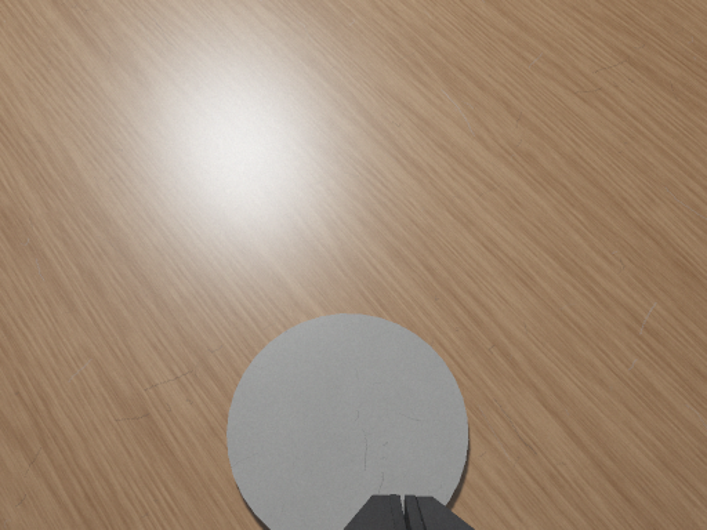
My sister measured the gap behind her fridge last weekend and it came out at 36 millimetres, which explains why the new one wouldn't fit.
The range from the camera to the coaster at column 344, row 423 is 260 millimetres.
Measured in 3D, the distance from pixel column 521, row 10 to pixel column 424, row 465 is 237 millimetres.
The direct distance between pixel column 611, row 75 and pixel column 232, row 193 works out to 192 millimetres.
